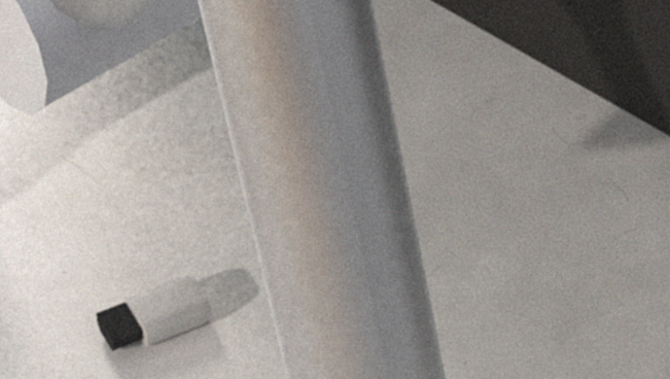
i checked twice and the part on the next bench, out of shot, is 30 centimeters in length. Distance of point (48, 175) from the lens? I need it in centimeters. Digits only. 168.5
